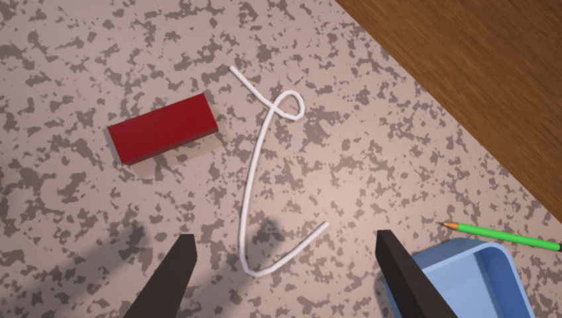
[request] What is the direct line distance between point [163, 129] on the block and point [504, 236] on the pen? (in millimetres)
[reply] around 306 millimetres
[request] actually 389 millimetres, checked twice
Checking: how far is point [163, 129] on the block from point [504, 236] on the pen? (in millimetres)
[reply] 389 millimetres
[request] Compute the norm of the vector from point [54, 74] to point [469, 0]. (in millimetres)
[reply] around 2249 millimetres
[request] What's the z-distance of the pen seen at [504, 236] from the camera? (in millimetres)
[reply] around 333 millimetres
